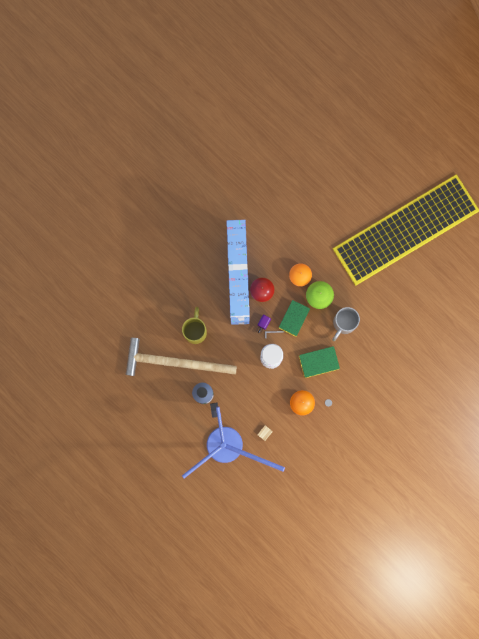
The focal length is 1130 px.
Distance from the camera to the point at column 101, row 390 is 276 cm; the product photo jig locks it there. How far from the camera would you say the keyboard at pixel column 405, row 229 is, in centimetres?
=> about 279 cm
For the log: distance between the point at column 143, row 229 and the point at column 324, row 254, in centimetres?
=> about 45 cm
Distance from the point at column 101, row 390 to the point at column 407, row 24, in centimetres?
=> about 120 cm
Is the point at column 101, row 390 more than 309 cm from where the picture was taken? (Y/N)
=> N
